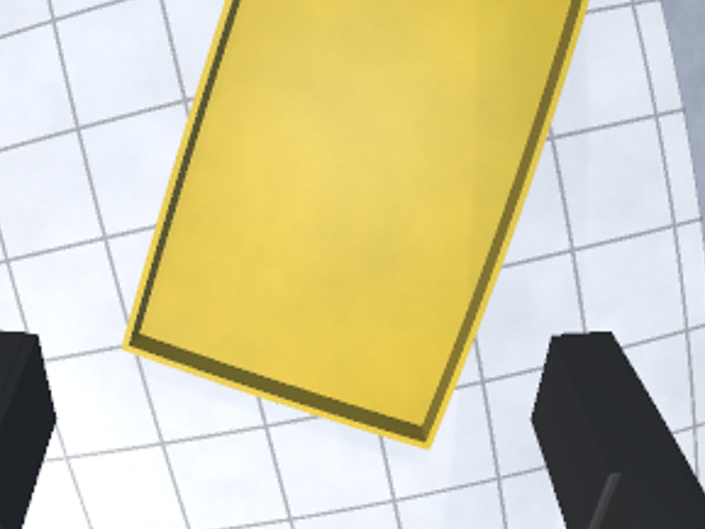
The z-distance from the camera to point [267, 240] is 37.7 cm.
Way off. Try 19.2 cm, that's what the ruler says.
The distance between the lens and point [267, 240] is 19.2 cm.
